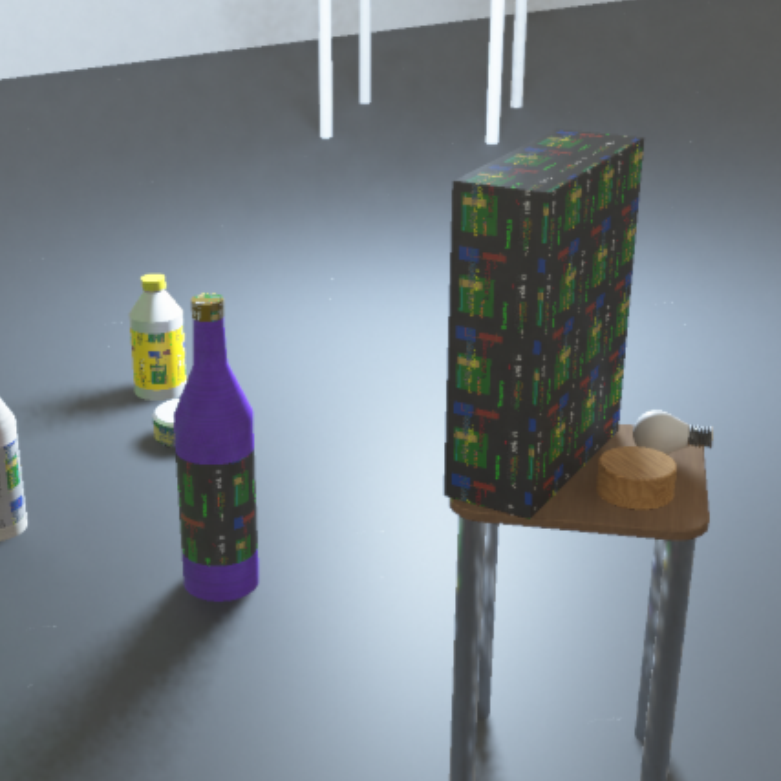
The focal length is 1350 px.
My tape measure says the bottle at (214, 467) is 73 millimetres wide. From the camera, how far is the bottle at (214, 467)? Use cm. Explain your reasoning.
Physical size = 7.3 cm (from the question)
Endpoints: (176, 448), (253, 445)
Apparent size = √((253 − 176)² + (448 − 445)²) = 77 px
Depth = focal length × physical size ÷ apparent size = 1350 × 7.3 ÷ 77 = 128.0 cm
